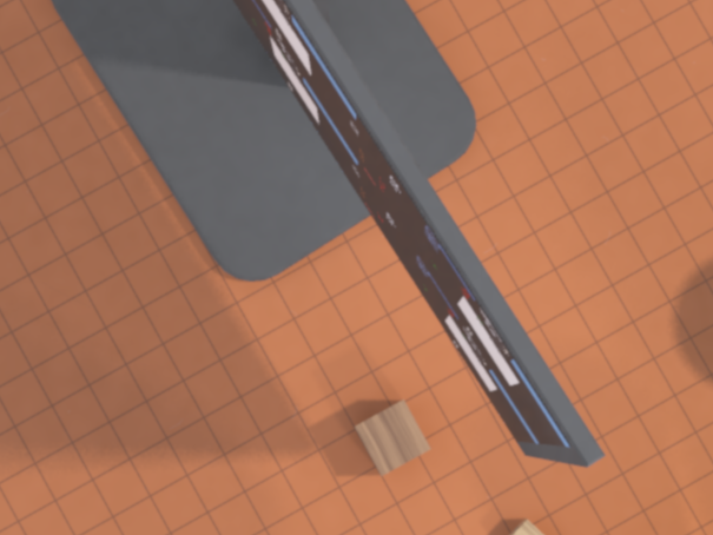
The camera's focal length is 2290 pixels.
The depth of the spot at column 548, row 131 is 1.3 m.
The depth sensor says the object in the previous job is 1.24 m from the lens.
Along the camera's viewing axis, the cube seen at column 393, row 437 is 1.26 m out.
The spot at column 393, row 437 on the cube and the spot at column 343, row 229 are 0.12 m apart.
